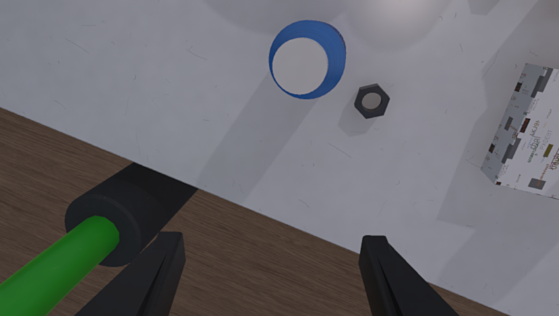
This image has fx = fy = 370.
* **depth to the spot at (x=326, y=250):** 127.3 cm
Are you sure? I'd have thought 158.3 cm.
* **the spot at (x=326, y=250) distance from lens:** 127.3 cm
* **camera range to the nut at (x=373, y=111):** 31.2 cm
